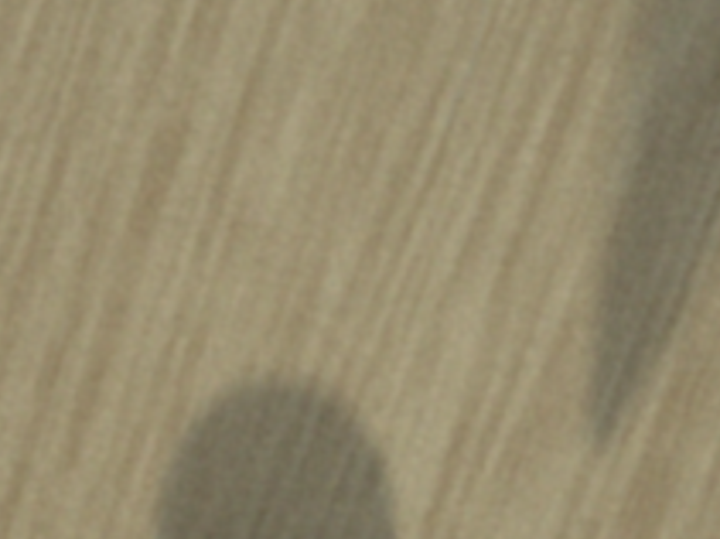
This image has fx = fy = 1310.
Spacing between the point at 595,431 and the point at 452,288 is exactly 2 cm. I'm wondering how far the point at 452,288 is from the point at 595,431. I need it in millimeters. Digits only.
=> 20
